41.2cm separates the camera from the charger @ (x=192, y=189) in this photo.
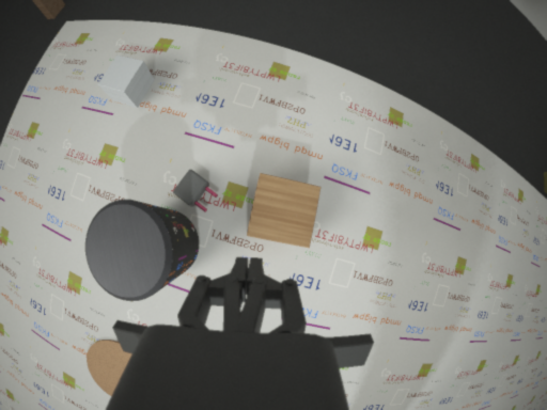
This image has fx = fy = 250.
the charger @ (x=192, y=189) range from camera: 41.2cm
